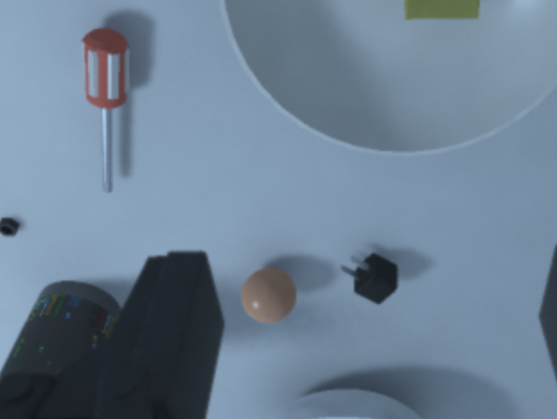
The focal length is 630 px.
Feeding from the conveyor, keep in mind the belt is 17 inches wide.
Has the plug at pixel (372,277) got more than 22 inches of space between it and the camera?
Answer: No.
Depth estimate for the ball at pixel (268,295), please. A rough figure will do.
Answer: Approx. 19 inches.
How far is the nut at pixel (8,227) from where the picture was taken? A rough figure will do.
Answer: Approx. 20 inches.
